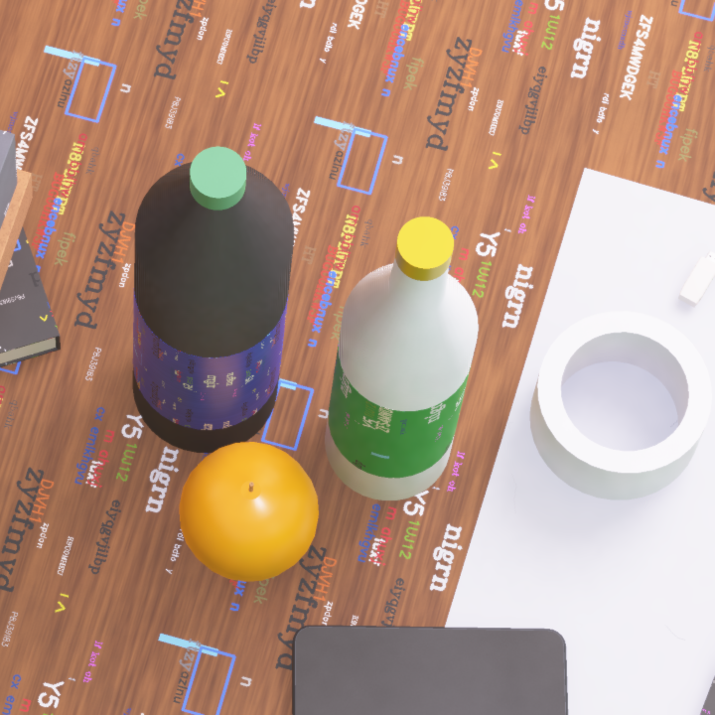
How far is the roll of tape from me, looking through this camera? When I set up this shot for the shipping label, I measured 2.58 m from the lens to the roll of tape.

2.58 m

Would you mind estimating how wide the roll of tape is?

0.11 m

